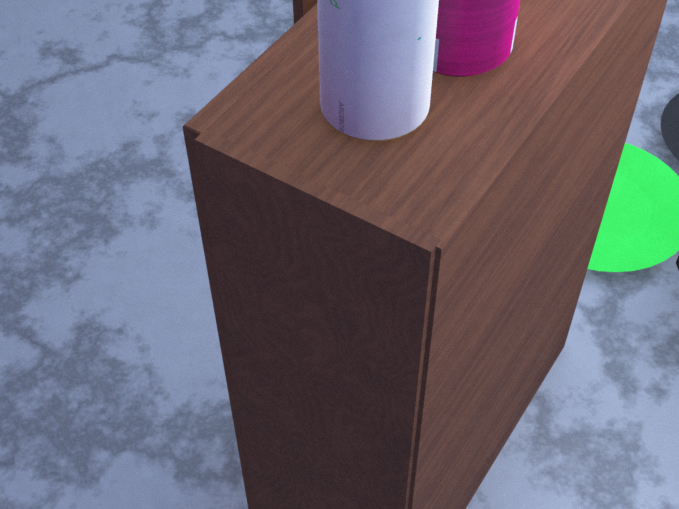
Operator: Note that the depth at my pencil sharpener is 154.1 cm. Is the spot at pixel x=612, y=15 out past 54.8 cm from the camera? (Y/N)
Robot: Y.
